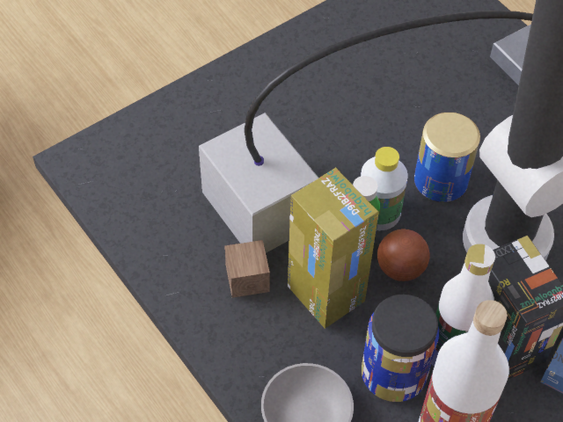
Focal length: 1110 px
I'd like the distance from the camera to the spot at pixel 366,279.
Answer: Looks like 53.8 inches.
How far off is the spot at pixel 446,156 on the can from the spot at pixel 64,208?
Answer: Approximately 47.5 inches.
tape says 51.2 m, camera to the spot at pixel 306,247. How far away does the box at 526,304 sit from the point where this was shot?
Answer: 48.8 inches or so.
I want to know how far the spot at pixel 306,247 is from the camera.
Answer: 51.2 m can't be right. It looks like about 51.2 inches.
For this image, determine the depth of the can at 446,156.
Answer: Depth: 55.8 inches.
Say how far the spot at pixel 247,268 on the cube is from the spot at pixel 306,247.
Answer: Estimated: 4.6 inches.
